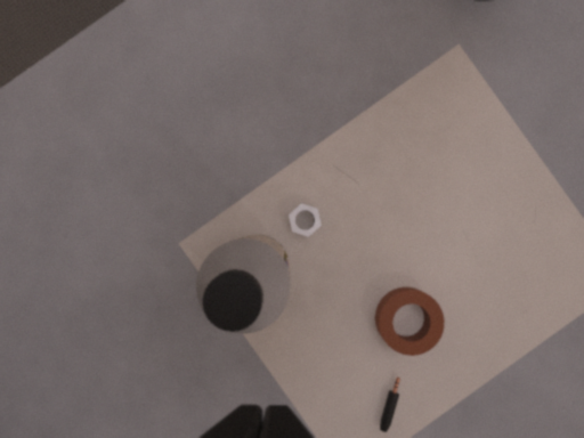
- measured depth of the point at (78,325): 0.4 metres
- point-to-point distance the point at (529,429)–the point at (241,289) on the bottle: 0.33 metres
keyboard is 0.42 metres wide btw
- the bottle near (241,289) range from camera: 0.22 metres
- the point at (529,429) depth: 0.4 metres
